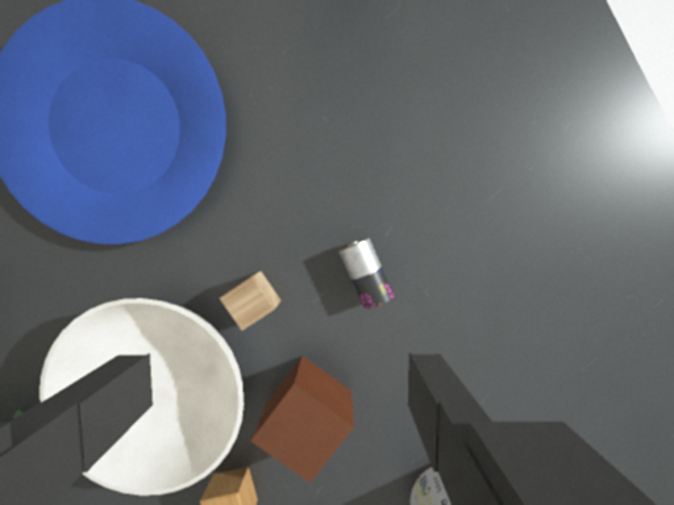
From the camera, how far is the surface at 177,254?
The camera is 28.5 cm from the surface at 177,254.
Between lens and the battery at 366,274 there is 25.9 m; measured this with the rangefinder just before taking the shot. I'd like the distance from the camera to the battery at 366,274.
I think there's been a mix-up: it looks like 25.9 cm, not 25.9 m.
